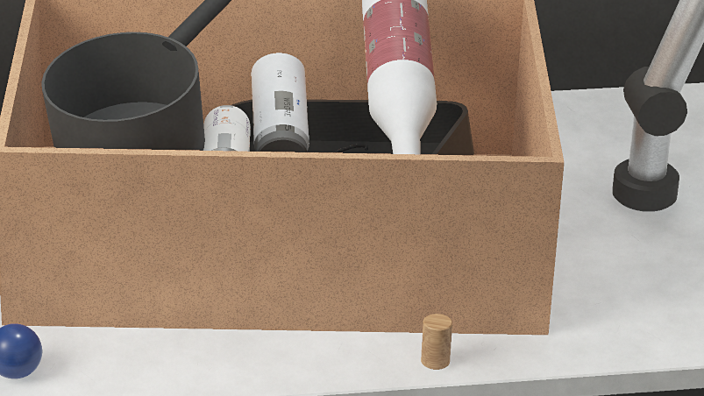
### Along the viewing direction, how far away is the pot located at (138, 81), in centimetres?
I'd estimate 267 centimetres.

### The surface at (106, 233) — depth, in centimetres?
Maybe 255 centimetres.

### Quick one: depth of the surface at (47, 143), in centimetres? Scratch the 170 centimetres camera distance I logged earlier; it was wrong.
Estimated at 294 centimetres.

